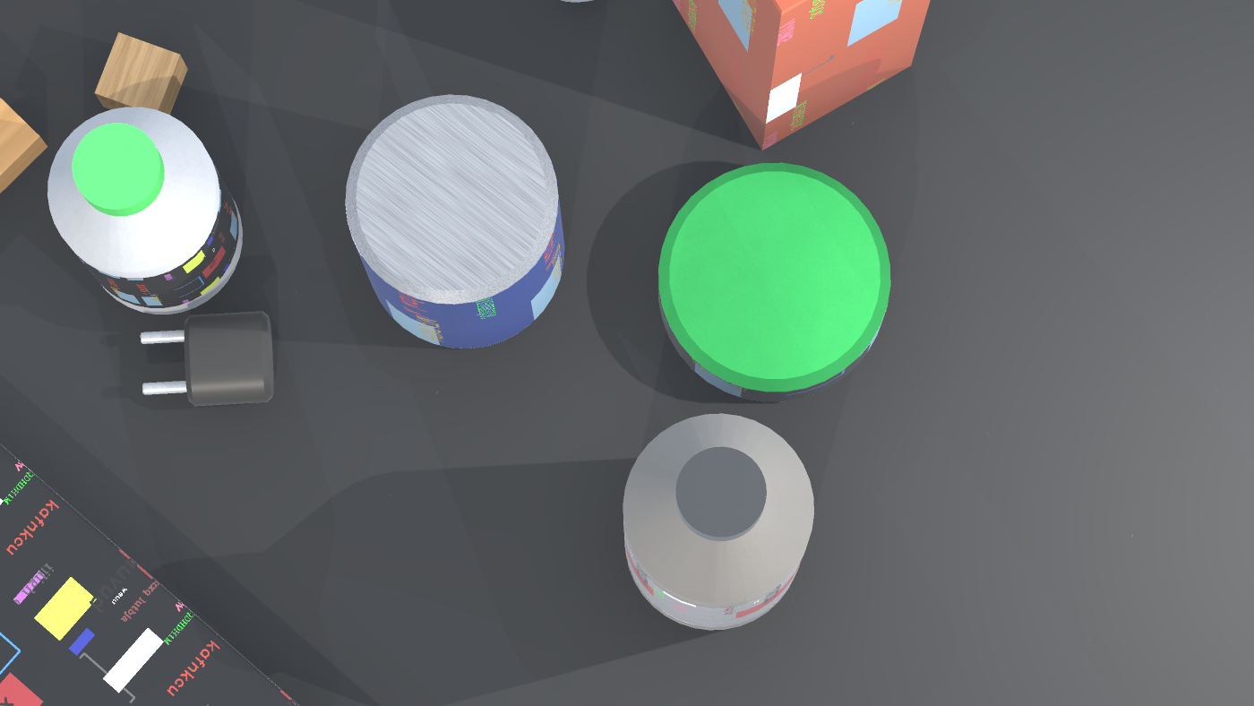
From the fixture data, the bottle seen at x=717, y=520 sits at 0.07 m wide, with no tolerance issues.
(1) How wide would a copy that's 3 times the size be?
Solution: 0.21 m
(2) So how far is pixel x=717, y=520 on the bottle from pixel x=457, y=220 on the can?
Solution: 0.16 m
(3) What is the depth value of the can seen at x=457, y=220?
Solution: 1.48 m
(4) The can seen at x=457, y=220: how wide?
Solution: 0.08 m
